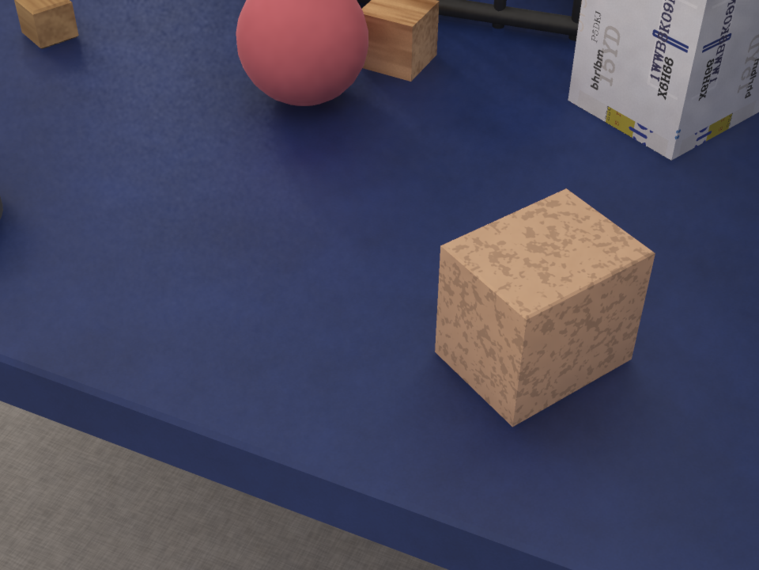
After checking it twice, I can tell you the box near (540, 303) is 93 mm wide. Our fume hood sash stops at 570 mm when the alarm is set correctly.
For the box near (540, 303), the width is 93 mm.
